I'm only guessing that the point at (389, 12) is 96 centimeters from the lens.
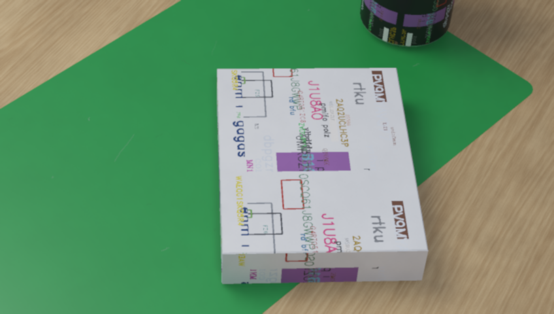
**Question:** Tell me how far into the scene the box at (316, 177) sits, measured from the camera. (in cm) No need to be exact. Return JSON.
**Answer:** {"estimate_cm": 82}

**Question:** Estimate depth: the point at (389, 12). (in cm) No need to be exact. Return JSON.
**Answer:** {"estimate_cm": 94}

